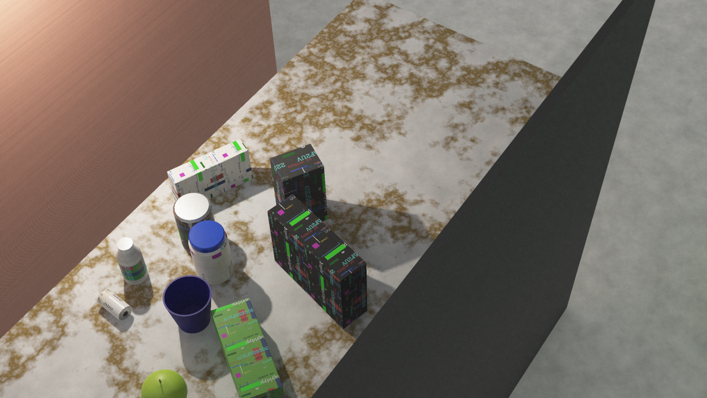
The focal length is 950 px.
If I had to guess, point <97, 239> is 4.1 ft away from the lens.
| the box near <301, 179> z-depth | 6 ft |
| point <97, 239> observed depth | 8.2 ft |
